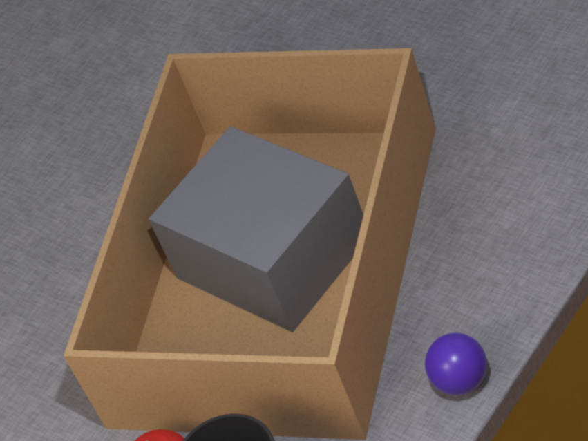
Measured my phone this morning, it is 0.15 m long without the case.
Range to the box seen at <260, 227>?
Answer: 1.84 m
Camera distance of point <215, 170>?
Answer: 1.91 m
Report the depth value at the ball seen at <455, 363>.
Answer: 1.74 m
